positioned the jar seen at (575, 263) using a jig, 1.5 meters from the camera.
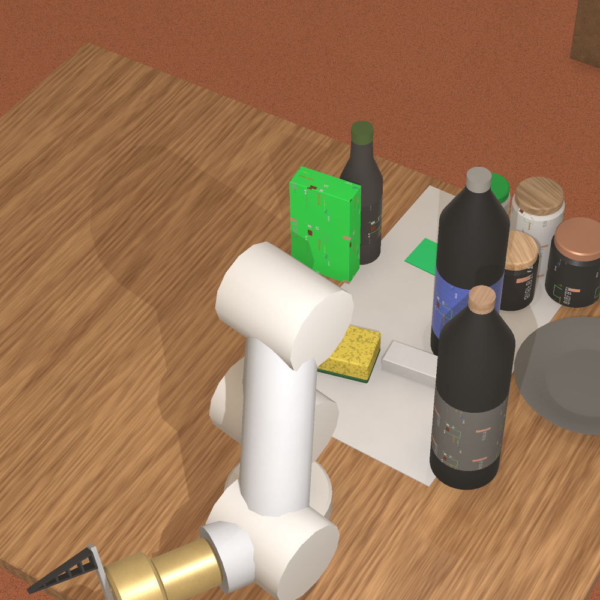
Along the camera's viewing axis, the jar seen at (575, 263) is 1.5 meters out.
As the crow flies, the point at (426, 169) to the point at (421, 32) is 0.41 meters.
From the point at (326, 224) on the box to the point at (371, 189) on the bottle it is 0.06 meters.
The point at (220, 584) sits 1.22 meters from the camera.
